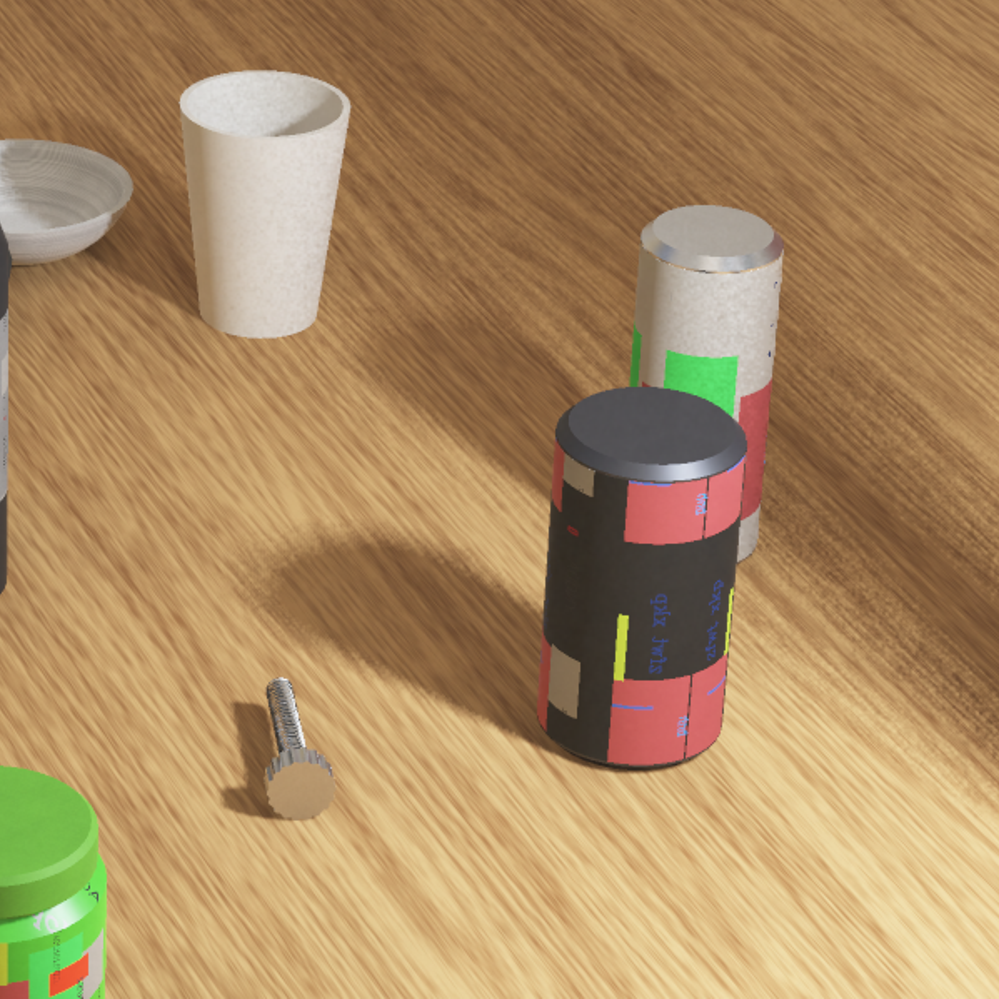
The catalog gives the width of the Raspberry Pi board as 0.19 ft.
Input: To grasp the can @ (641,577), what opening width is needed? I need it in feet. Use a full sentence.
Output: The width across the can @ (641,577) works out to 0.2 ft.
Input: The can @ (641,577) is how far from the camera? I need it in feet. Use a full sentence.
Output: Measured from the camera, the can @ (641,577) is 5 ft away.
